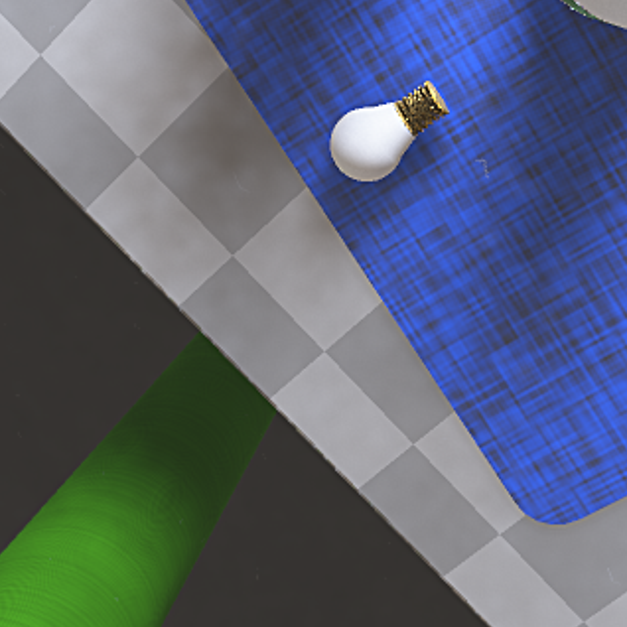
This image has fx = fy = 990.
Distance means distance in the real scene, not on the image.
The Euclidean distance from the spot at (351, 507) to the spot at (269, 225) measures 888mm.
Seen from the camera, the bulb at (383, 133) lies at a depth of 327mm.
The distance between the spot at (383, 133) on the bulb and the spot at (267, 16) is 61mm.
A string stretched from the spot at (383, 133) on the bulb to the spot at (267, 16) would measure 61mm.
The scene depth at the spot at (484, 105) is 338mm.
